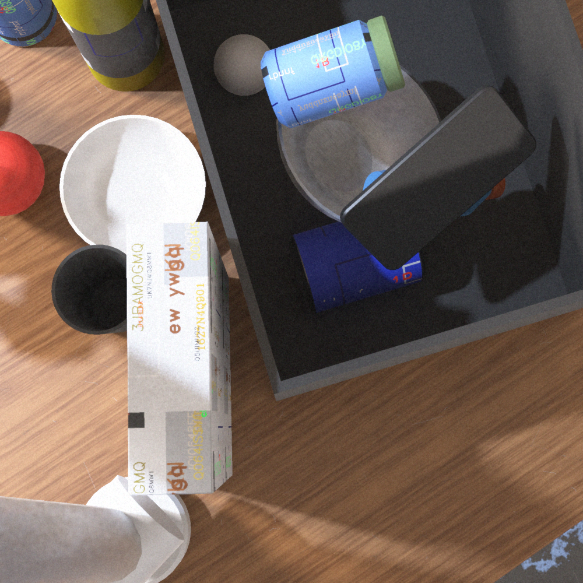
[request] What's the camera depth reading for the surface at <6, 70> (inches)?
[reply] approximately 40.6 inches
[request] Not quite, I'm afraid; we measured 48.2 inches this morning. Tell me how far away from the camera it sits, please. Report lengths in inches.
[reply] 48.2 inches
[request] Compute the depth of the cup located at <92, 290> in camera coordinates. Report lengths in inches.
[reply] approximately 46.4 inches
